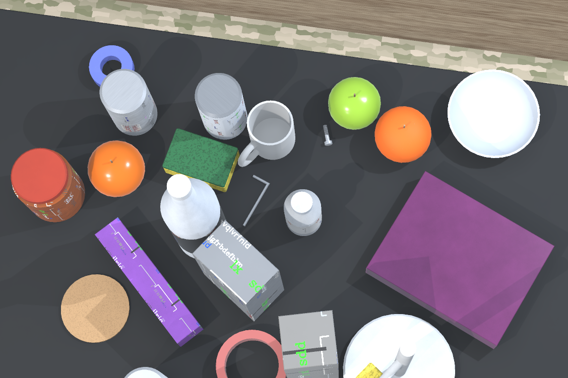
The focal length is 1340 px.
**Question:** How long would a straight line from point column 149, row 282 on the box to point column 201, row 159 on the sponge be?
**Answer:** 0.19 m

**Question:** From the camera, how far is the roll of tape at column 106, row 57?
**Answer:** 1.99 m

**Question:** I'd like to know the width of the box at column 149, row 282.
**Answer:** 0.04 m

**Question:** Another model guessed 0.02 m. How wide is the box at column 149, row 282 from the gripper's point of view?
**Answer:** 0.04 m

